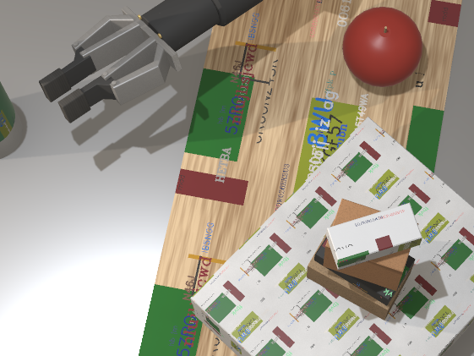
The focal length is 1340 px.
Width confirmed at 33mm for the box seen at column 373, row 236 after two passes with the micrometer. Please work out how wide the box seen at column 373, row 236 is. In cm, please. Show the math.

Actual size = 3.3 cm (given)
No estimate is needed, so the answer is 3.3 cm.
